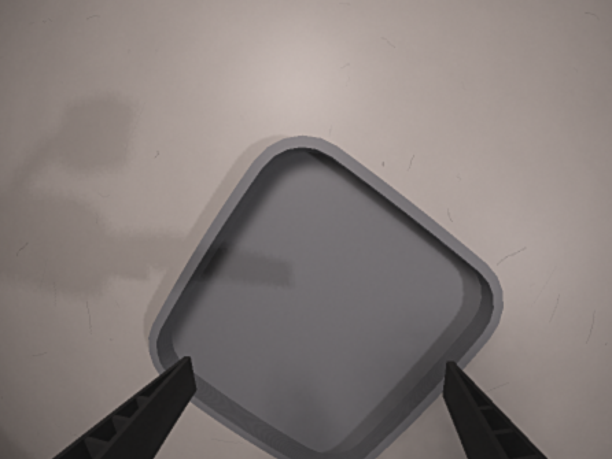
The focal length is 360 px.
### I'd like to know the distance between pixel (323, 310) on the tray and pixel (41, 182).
23.8 centimeters

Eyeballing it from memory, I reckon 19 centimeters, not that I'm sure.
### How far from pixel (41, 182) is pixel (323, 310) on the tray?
23.8 centimeters

